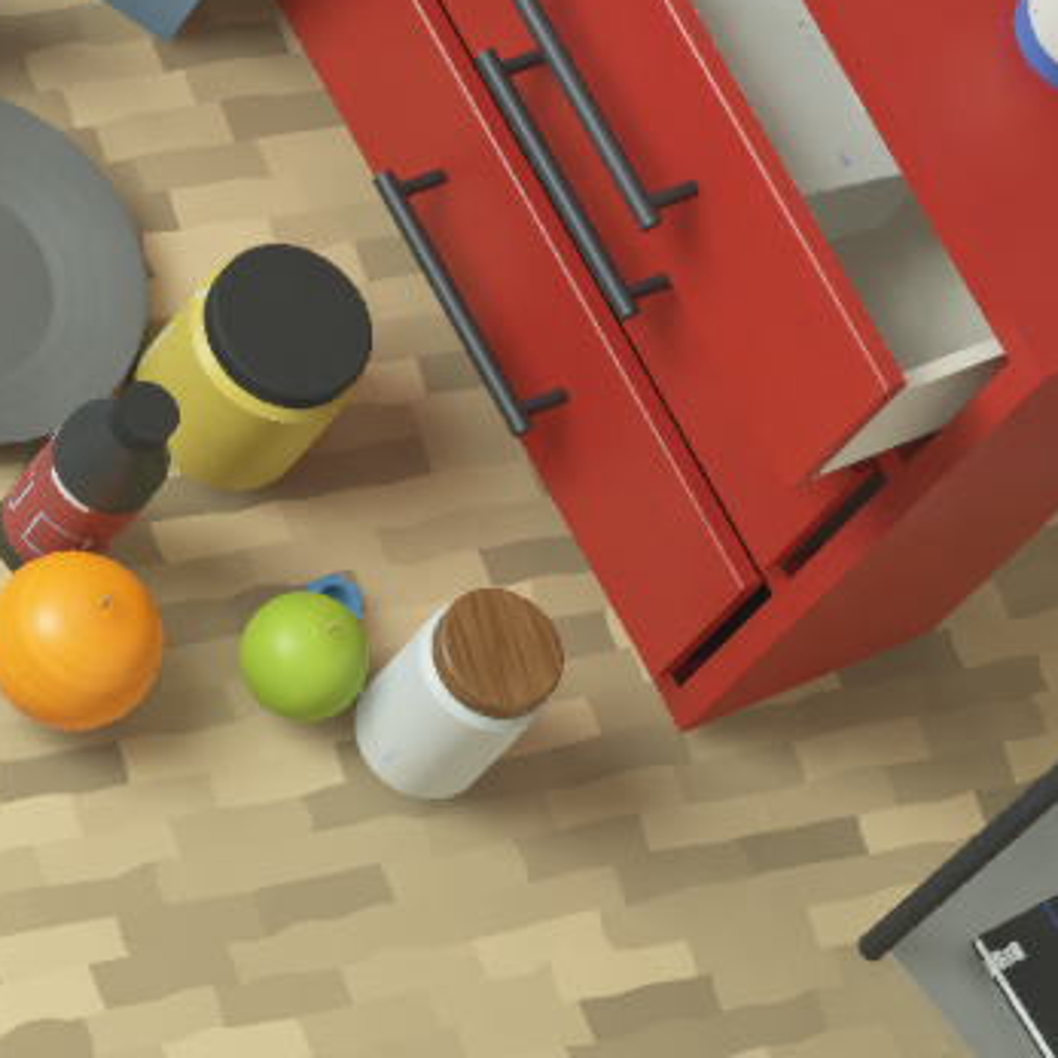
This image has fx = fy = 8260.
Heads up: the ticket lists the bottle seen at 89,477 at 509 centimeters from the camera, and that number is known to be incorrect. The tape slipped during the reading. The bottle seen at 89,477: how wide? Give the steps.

Depth ≈ 374.7 cm
Edges: (46, 444), (132, 517)
Apparent size = √((132 - 46)² + (517 - 444)²) = 113 px
Real size = depth · apparent size / focal length = 374.7 · 113 / 8260 = 5.1 cm
